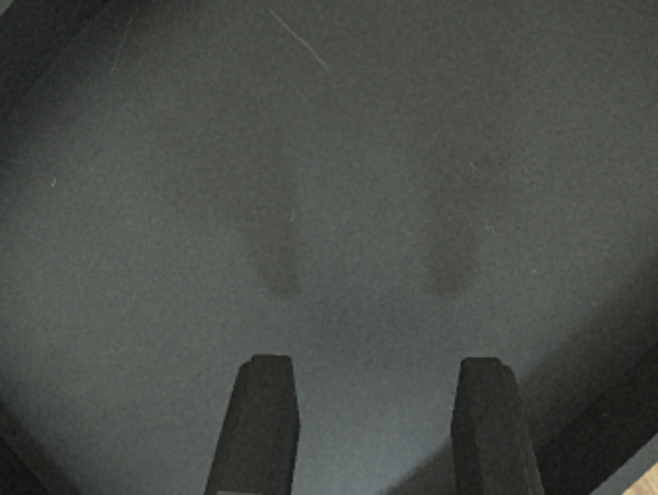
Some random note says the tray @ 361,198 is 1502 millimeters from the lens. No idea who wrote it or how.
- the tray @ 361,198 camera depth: 139 millimeters
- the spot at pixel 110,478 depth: 150 millimeters
